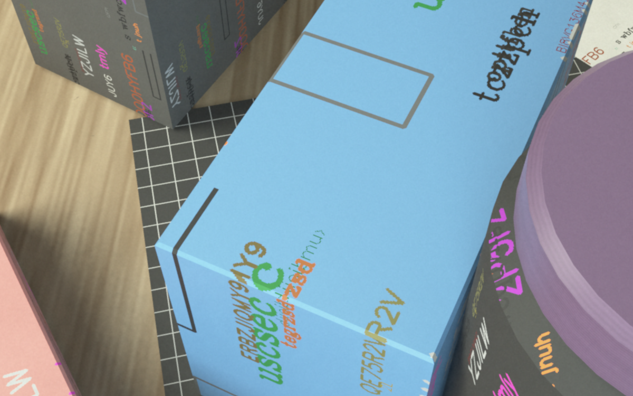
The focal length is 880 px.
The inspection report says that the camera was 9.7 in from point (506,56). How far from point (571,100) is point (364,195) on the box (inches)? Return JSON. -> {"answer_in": 2.7}
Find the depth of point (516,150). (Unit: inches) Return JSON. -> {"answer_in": 8.9}
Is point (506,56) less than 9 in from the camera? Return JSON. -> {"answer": false}
